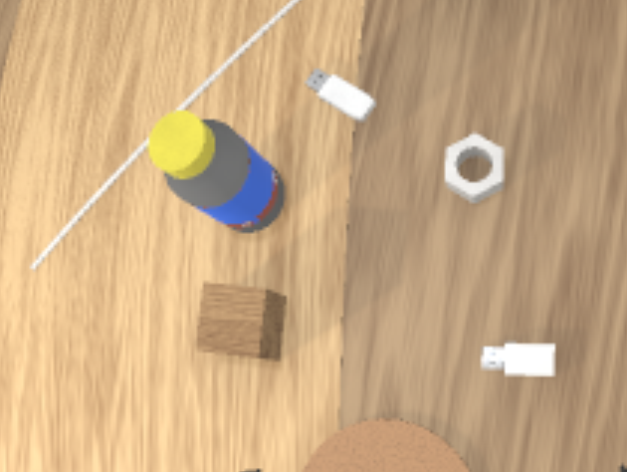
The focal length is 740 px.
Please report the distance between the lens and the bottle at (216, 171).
I'd say 36 centimetres.
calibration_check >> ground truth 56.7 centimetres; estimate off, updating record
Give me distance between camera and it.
It's 56.7 centimetres, as stated.
